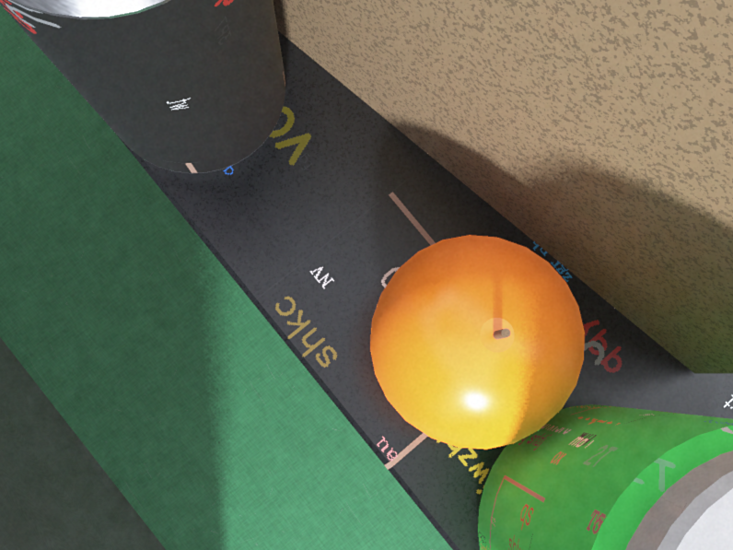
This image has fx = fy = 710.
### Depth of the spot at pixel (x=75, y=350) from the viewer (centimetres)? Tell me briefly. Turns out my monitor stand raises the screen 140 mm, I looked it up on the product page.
The range from the camera to the spot at pixel (x=75, y=350) is 102.9 cm.

